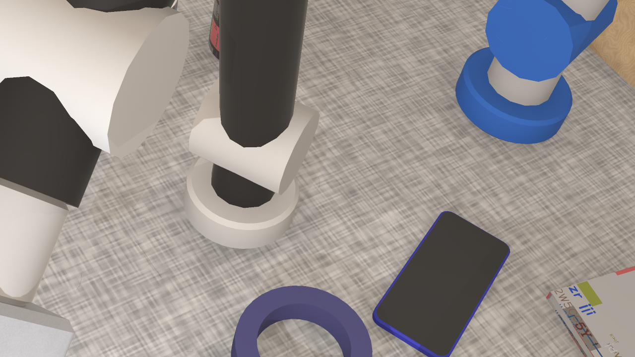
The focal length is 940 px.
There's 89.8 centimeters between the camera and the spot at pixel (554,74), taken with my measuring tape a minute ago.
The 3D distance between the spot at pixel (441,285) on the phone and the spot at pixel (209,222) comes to 21.1 centimeters.
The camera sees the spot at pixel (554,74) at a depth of 89.8 centimeters.
